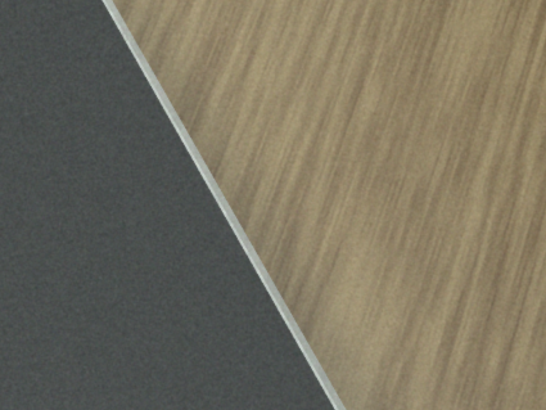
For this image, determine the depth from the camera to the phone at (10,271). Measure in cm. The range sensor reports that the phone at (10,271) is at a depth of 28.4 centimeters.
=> 28.4 centimeters.
